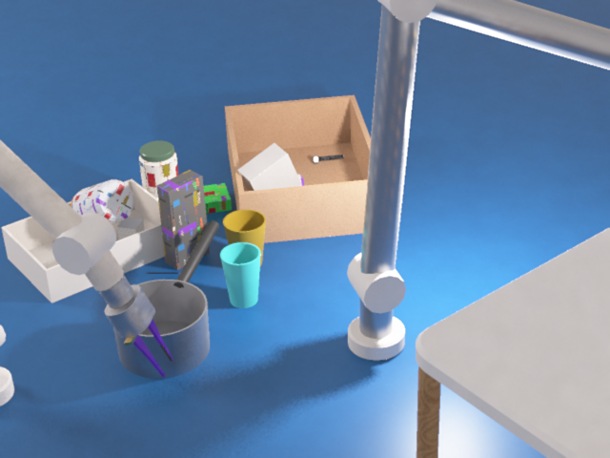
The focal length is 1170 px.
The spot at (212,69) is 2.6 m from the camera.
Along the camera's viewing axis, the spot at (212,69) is 2.6 m out.
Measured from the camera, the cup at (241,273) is 1.8 m away.
